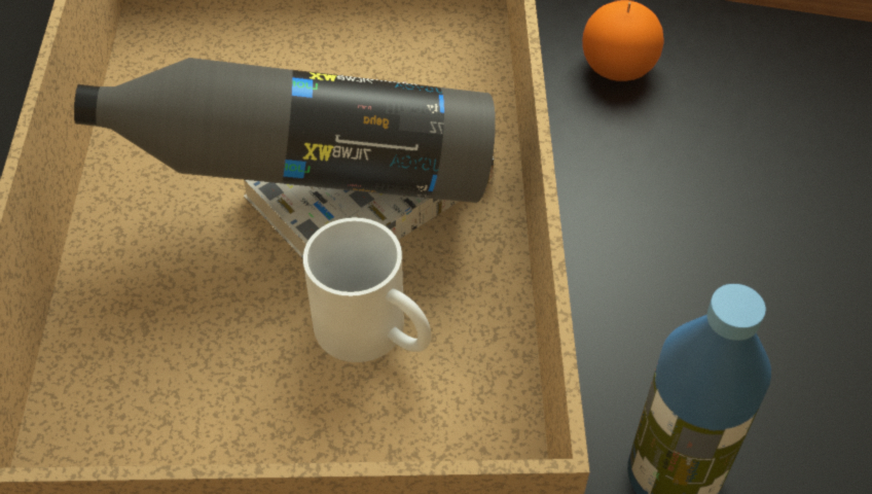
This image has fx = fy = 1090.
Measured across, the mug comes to 6.8 cm.
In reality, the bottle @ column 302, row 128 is 8.5 cm wide.
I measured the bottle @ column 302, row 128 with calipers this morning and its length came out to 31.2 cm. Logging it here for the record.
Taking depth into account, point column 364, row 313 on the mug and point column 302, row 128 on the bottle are 14.5 cm apart.
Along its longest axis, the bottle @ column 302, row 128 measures 31.2 cm.
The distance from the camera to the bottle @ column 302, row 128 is 80.4 cm.
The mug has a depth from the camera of 78.1 cm.
